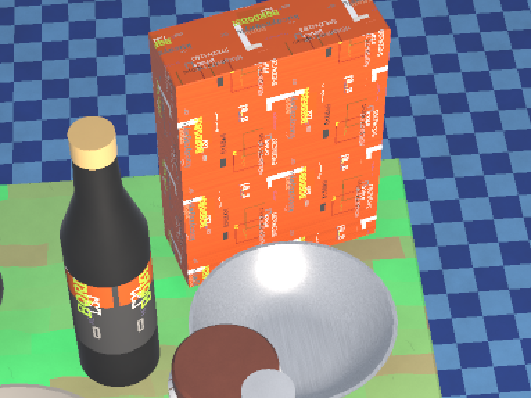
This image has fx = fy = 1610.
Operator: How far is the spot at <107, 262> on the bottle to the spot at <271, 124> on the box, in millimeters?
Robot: Roughly 158 mm.
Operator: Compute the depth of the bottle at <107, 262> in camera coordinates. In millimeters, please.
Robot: Estimated at 1066 mm.
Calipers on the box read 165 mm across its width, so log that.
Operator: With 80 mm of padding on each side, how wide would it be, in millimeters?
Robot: It works out to 325 mm.
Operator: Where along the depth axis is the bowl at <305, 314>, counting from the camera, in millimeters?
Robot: Depth: 1210 mm.
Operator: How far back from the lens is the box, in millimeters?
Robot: 1121 mm.
